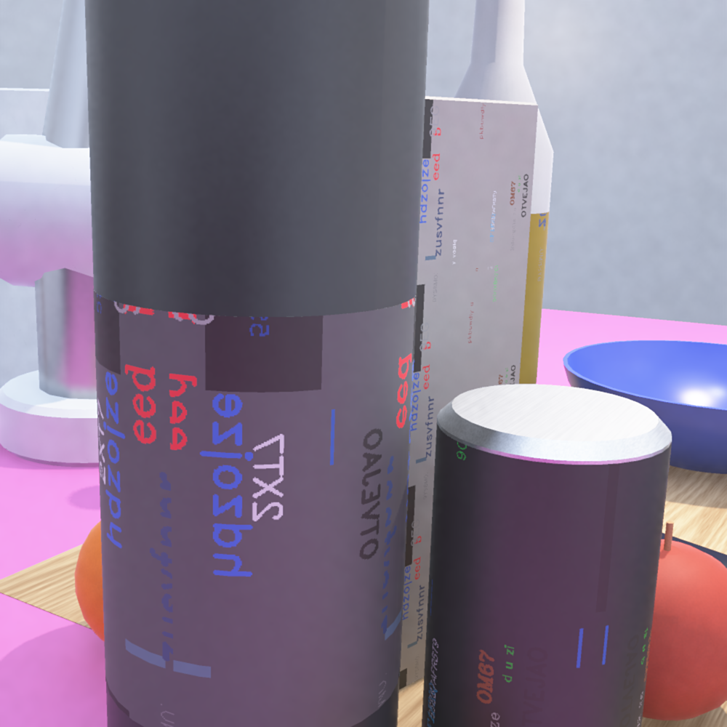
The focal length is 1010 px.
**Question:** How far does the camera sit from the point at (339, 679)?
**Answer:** It's about 26.9 centimeters away.

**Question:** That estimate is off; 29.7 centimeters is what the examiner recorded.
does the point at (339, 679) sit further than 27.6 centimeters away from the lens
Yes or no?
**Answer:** yes

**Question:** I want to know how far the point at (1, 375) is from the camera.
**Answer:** 240 centimeters.

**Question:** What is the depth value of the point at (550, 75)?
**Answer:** It's 313.8 centimeters away.

